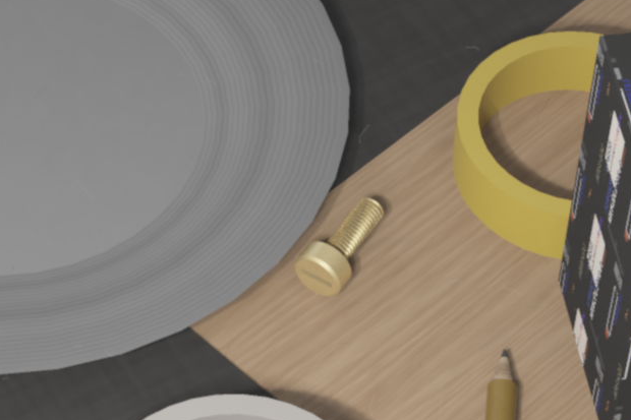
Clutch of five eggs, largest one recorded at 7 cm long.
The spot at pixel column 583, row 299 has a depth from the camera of 85 cm.
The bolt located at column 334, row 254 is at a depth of 87 cm.
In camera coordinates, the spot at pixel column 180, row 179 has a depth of 91 cm.
